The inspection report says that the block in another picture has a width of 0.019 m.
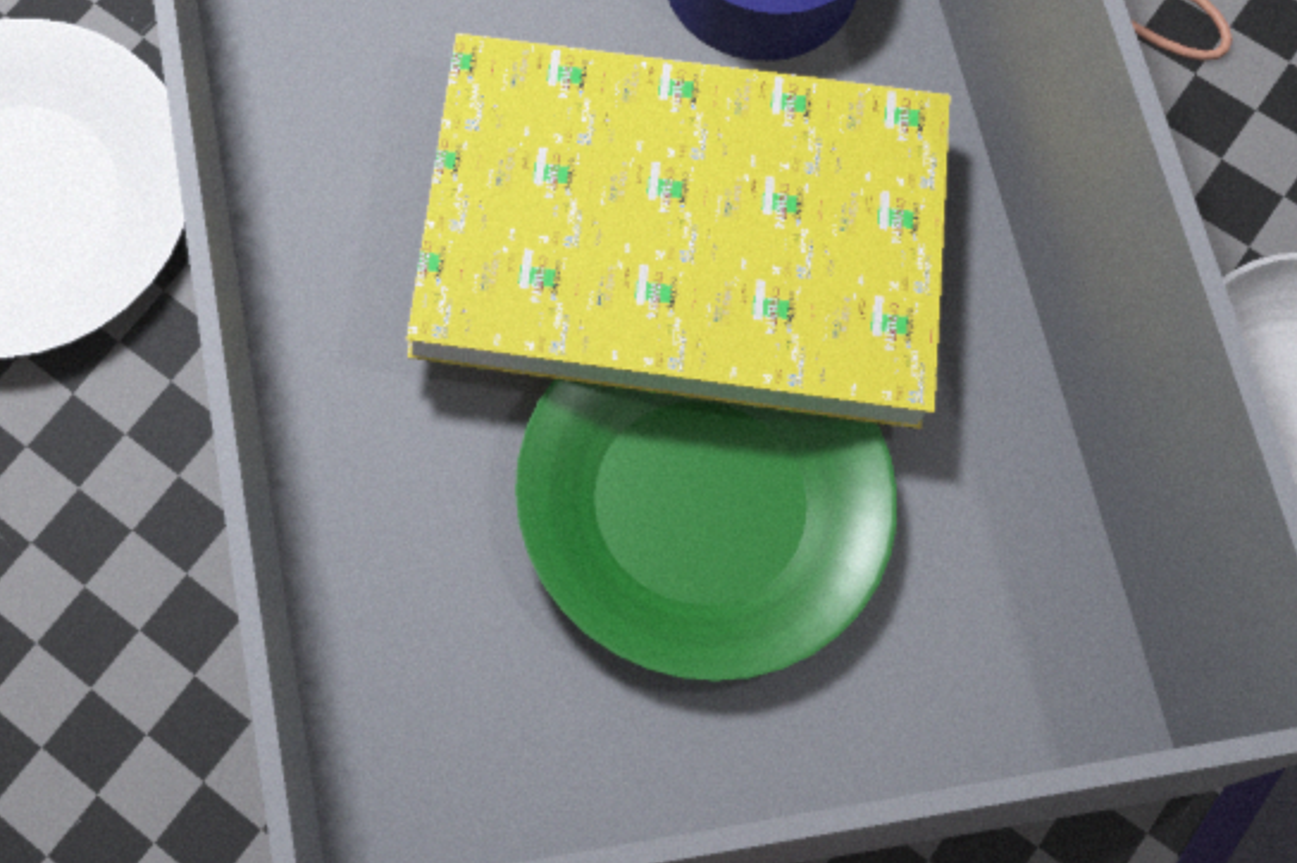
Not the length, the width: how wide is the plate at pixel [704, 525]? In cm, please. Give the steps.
Distance from the camera ≈ 83.7 cm
Opposite edges: (517, 513), (886, 564)
Size in pixels = √((886 - 517)² + (564 - 513)²) = 373 px
Focal length ≈ 1820 px
Physical size = distance from the camera · size in pixels / focal length = 83.7 · 373 / 1820 = 17.2 cm
